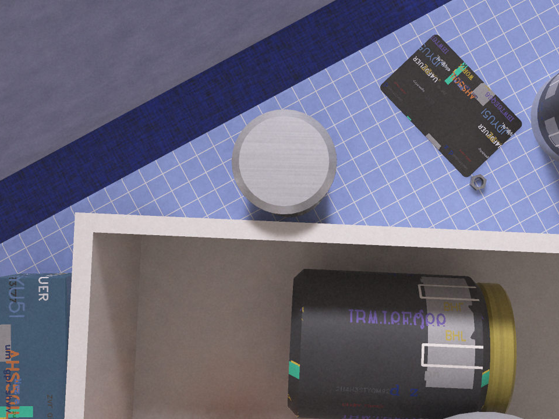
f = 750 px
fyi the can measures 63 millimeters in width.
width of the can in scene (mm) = 63
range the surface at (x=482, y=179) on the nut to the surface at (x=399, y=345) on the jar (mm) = 177
